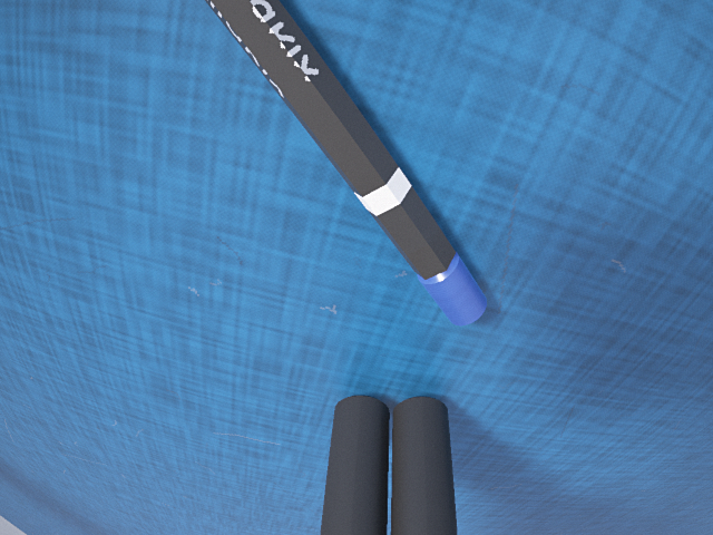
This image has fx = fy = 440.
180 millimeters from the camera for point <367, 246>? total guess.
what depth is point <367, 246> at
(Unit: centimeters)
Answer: Estimated at 7.5 cm.
